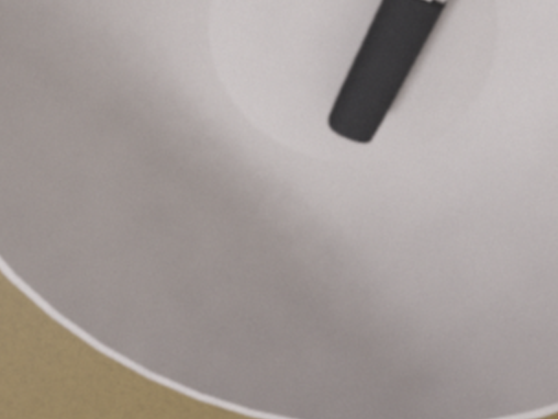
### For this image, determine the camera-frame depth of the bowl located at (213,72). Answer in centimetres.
19

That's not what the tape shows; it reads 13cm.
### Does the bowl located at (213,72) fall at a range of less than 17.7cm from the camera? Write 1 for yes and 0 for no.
1

